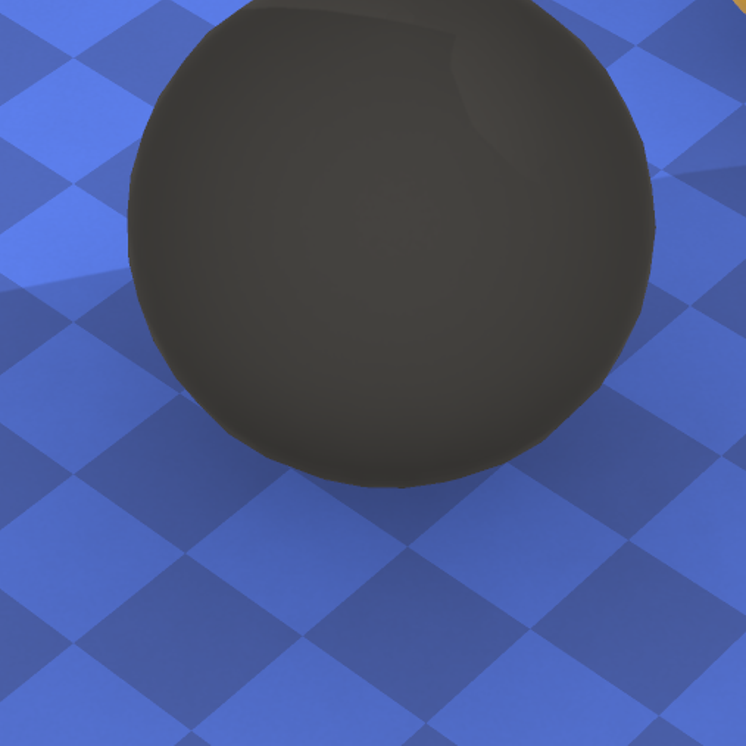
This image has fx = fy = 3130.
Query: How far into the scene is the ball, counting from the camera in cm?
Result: 36 cm
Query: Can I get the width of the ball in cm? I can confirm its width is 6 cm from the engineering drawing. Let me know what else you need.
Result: 6 cm
